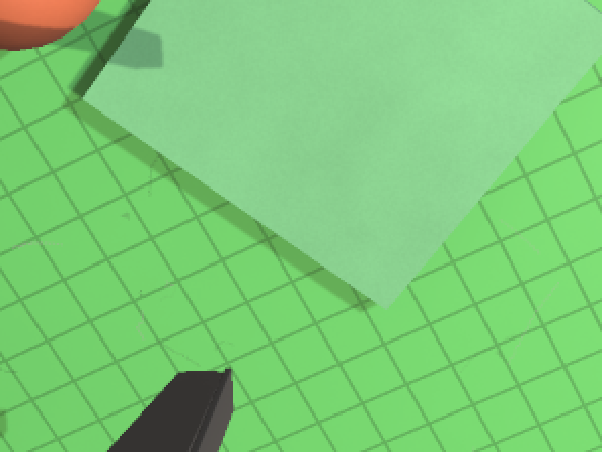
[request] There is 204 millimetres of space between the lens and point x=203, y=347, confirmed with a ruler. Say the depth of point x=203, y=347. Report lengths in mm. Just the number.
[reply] 204
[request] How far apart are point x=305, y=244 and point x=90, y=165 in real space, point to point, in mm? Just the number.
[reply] 39
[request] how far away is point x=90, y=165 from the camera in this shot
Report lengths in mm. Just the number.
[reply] 193
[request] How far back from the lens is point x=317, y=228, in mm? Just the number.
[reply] 189
